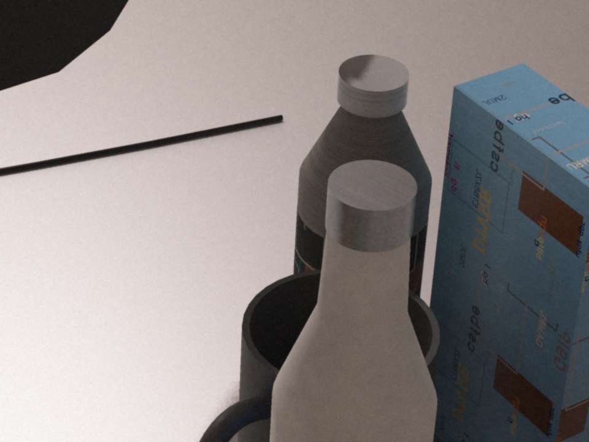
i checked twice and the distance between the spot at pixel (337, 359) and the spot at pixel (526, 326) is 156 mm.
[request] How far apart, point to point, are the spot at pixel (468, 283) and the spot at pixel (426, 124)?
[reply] 291 mm
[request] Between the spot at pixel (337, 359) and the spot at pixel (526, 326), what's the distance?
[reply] 156 mm
